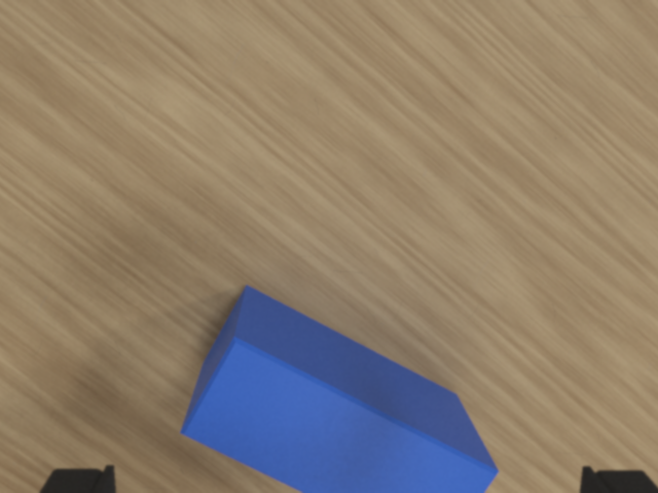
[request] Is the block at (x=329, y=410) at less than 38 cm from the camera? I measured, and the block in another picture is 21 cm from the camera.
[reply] yes
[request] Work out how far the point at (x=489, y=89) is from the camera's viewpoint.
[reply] Measured from the camera, the point at (x=489, y=89) is 30 cm away.
